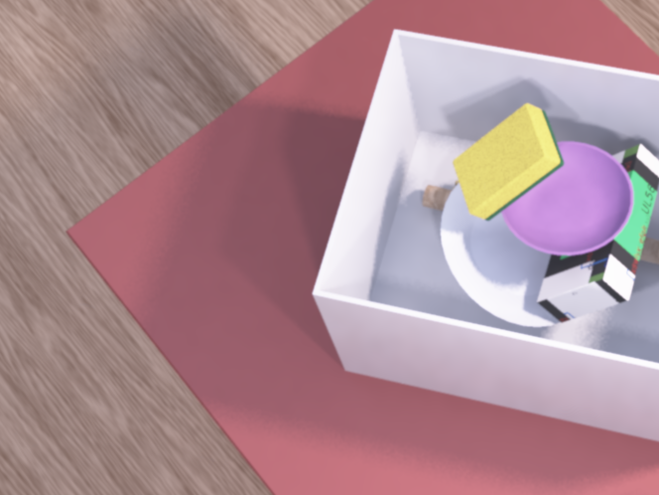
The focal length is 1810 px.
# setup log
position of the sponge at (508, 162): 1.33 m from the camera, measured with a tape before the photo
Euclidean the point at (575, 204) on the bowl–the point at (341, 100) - 0.26 m.
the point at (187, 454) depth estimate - 2.01 m.
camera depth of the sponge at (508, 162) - 1.33 m.
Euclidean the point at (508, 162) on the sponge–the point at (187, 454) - 0.79 m.
